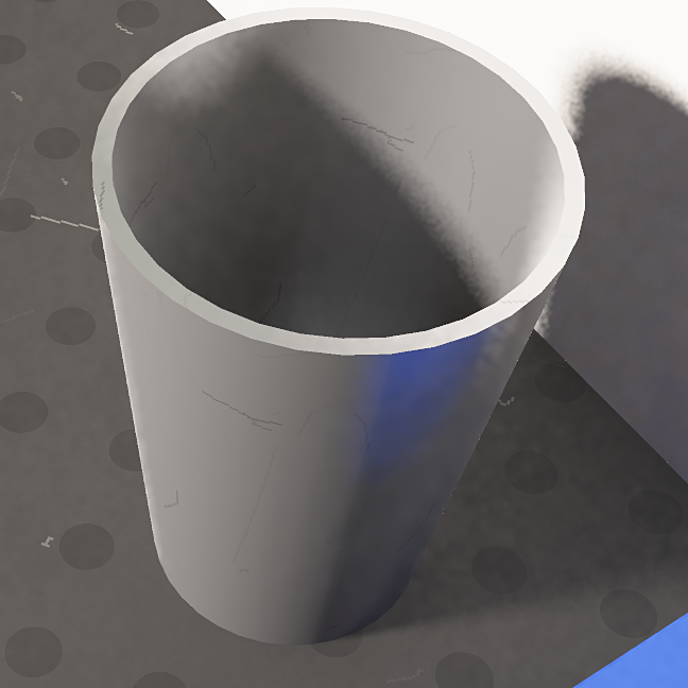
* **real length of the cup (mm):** 107
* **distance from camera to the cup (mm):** 314
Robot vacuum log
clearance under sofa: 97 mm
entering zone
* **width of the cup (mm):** 69
